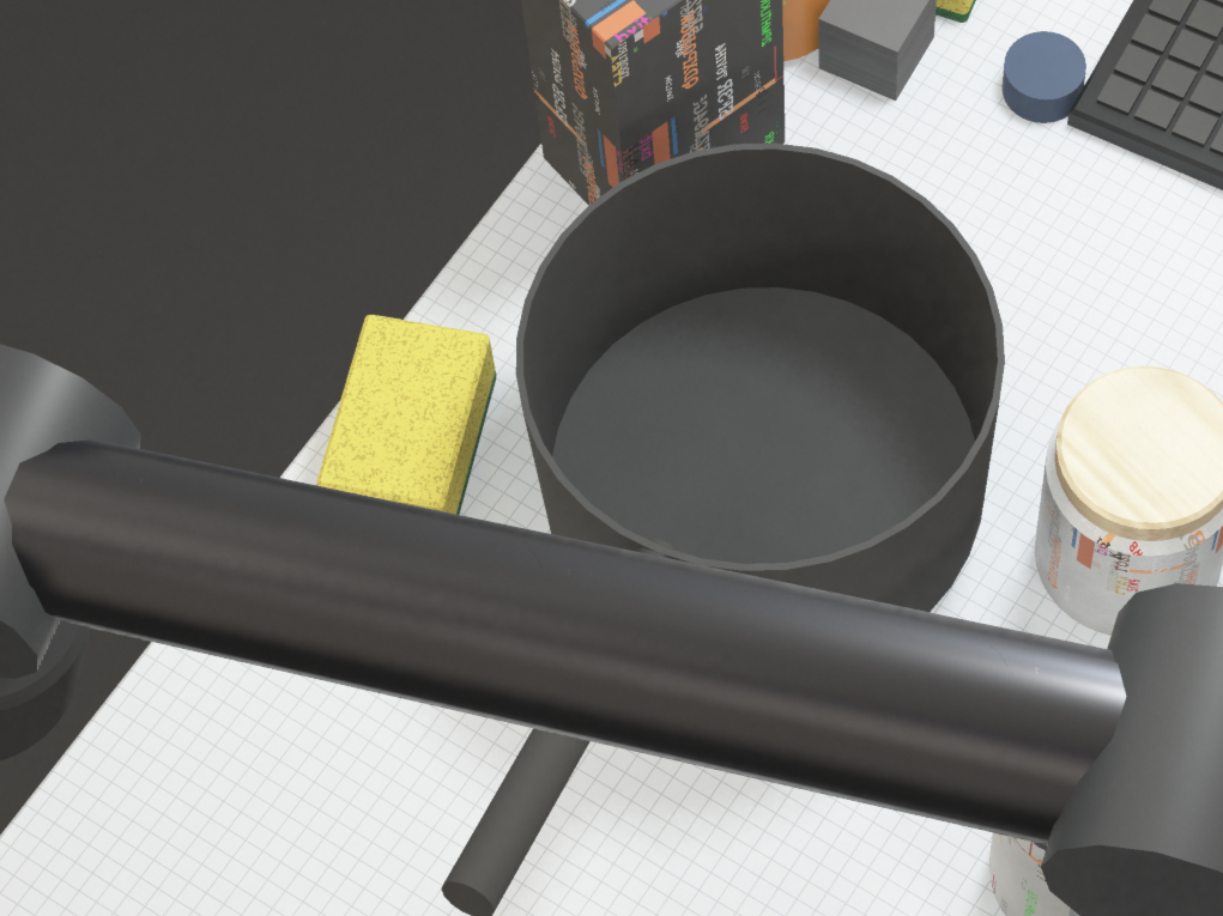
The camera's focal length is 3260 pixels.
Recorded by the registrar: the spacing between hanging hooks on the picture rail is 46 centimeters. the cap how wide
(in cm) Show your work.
Distance ≈ 150.5 cm
Endpoints: (1003, 73), (1084, 80)
Size in the image = √((1084 − 1003)² + (80 − 73)²) = 81 px
Real size = distance × size in the image ÷ focal length = 150.5 × 81 ÷ 3260 = 3.7 cm
